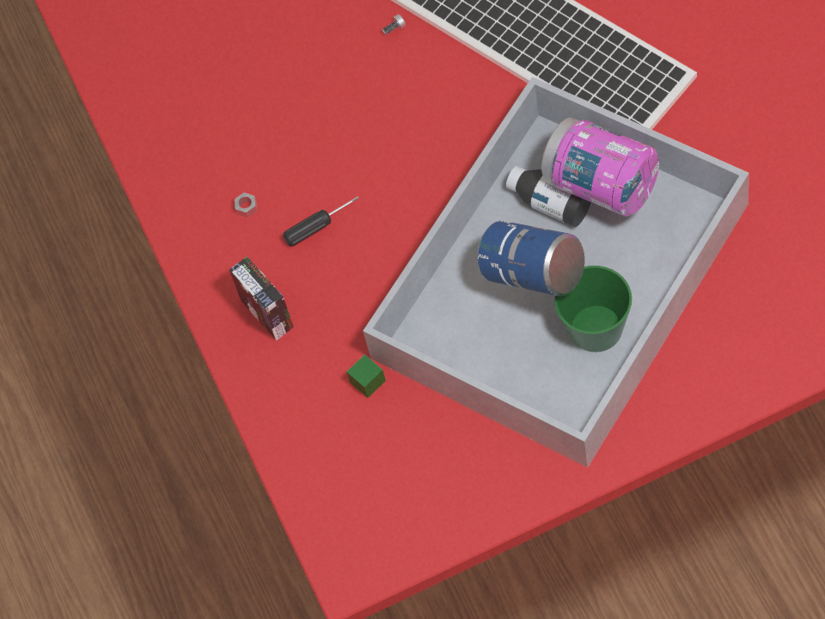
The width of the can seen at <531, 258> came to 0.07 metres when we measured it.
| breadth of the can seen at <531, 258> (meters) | 0.07 |
